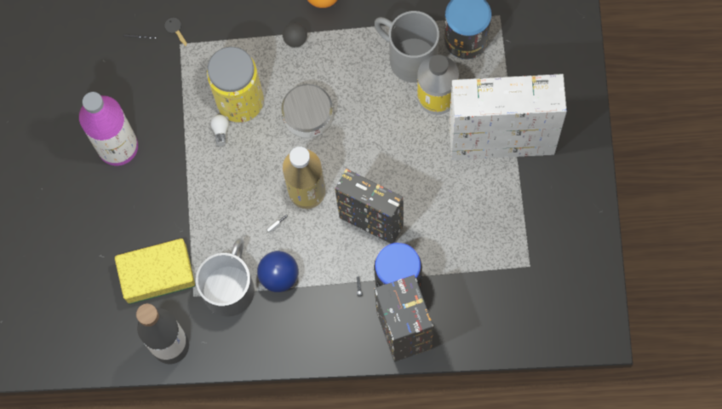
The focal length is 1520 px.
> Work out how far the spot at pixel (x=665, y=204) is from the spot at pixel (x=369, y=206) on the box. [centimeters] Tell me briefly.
They're about 98 cm apart.
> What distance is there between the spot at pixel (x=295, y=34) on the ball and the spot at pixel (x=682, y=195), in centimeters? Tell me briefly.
Looks like 99 cm.
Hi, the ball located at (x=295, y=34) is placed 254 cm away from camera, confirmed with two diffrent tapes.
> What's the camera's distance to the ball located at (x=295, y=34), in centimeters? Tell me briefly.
It's 254 cm away.
